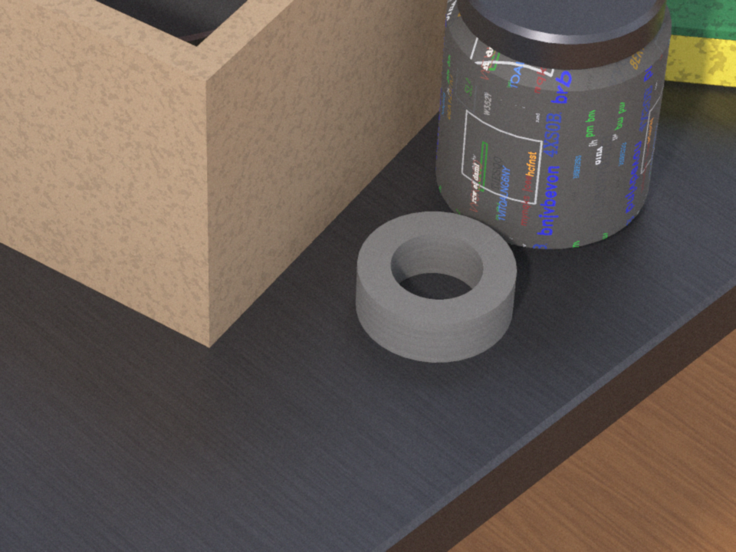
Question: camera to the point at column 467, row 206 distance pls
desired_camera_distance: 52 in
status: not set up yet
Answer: About 37.5 in

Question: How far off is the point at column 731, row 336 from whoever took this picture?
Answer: About 77.1 in

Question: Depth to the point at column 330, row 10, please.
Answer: About 35.1 in

